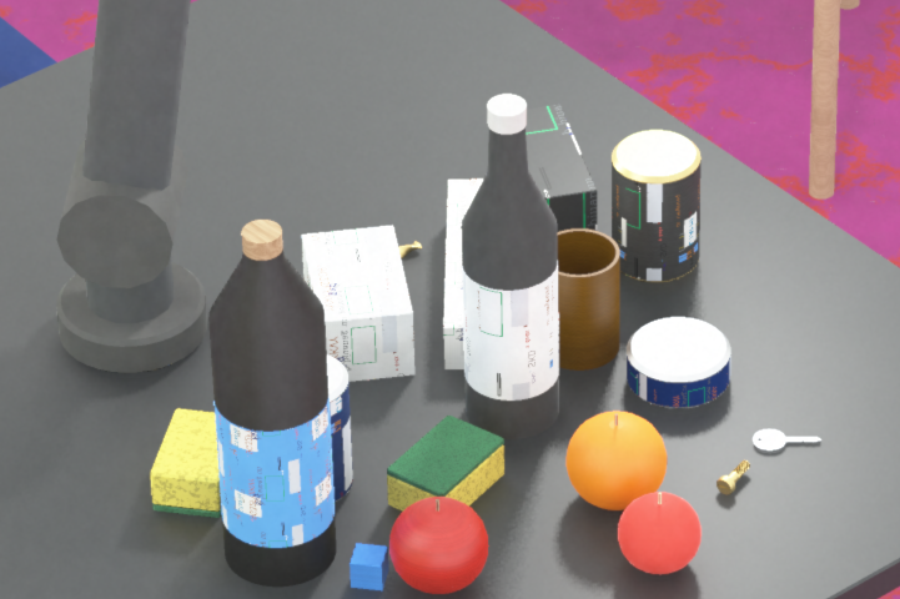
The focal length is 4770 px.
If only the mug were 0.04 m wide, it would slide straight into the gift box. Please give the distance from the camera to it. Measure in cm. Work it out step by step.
Physical size: about 5.1 cm
Edges: (558, 299), (619, 299)
Apparent size = 619 - 558 = 61 px
Depth = focal length * physical size / apparent size = 4770 * 5.1 / 61 = 398.8 cm
